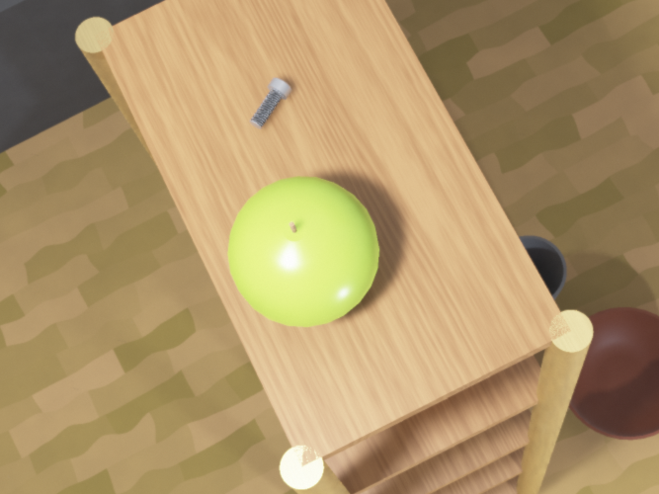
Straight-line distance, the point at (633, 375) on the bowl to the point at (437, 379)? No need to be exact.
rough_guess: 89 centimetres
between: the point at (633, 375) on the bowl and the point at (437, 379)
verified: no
70 centimetres

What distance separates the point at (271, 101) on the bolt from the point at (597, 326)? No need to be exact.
69 centimetres

